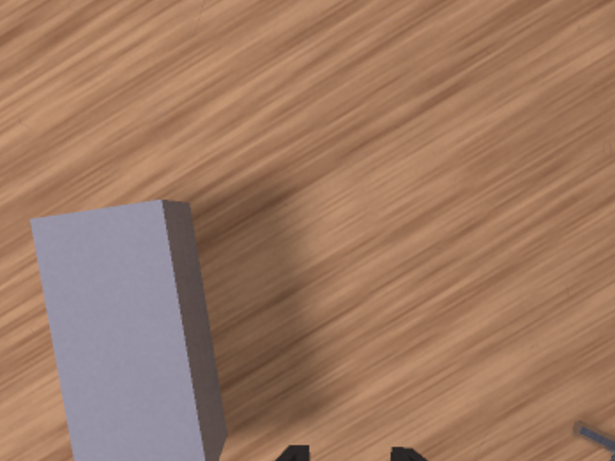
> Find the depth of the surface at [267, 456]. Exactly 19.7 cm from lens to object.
19.7 cm from the camera.
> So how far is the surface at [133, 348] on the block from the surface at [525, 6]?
Straight line: 17.1 cm.
